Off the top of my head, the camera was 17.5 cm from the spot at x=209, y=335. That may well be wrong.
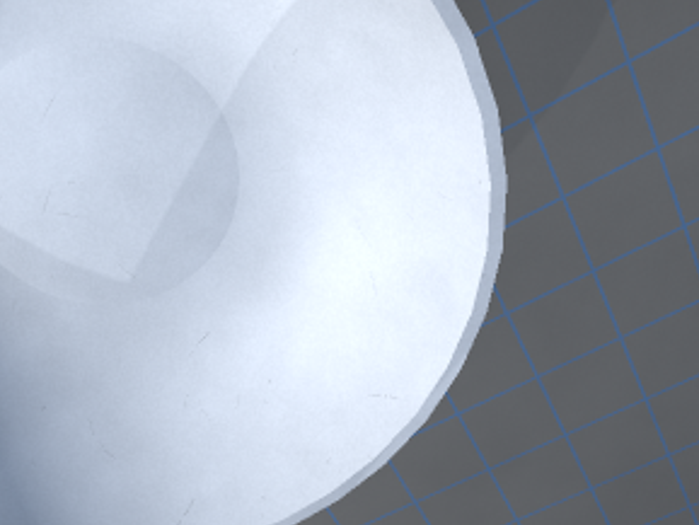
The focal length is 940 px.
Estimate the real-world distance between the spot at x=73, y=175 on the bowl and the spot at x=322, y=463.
approximately 8.9 cm
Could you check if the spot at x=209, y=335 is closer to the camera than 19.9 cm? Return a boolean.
false
